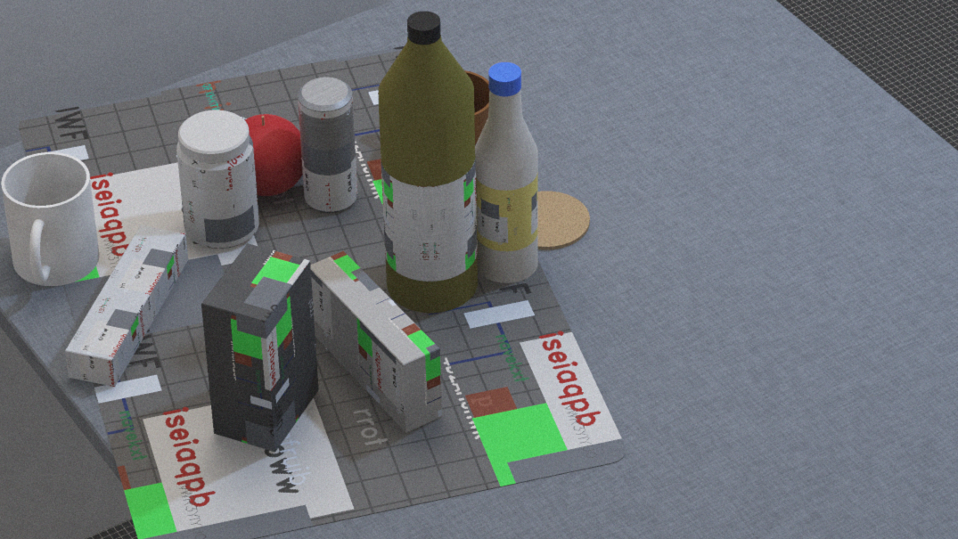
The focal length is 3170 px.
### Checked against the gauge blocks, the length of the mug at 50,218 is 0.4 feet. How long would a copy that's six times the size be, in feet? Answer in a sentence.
That would be 2.4 feet.

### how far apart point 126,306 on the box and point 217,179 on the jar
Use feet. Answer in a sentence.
I get 0.5 feet.

